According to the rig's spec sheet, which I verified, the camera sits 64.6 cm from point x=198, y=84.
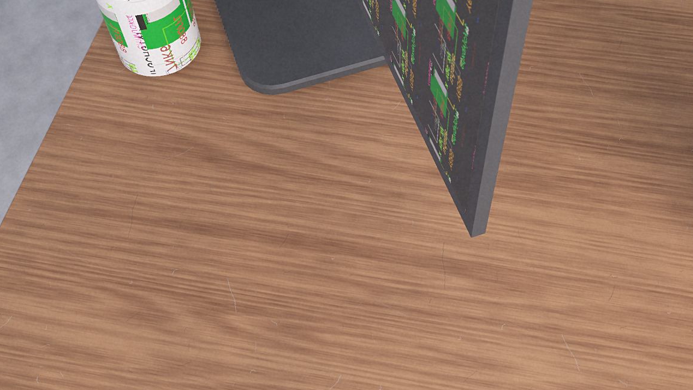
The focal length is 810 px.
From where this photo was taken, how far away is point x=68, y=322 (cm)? 54 cm.
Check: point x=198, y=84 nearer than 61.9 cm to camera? No.
